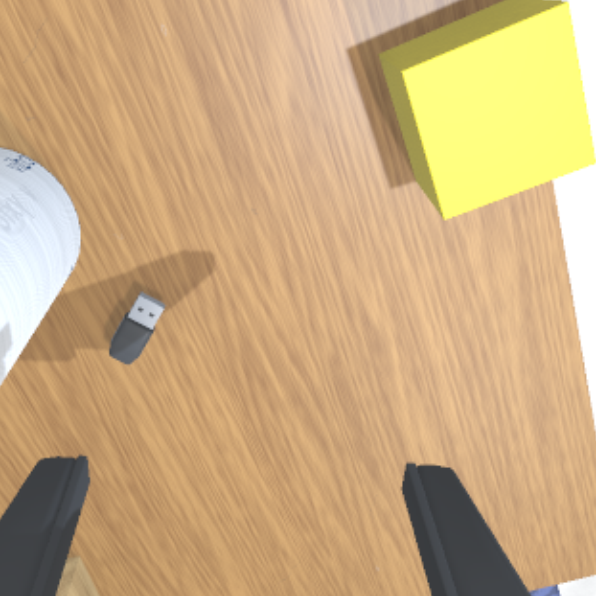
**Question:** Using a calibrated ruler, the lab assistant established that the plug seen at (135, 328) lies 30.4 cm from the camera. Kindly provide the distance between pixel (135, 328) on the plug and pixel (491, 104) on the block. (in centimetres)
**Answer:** roughly 16.6 cm

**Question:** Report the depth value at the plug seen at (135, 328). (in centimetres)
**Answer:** 30.4 cm

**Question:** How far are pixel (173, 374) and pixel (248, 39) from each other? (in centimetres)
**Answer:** roughly 14.6 cm

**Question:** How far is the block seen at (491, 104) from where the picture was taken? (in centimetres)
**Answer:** roughly 23.4 cm

